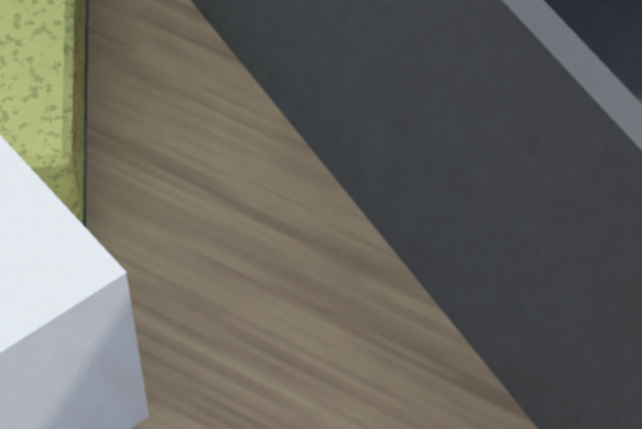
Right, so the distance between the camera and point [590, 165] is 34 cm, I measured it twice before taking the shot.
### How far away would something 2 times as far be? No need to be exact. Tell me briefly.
That comes to 68 cm.

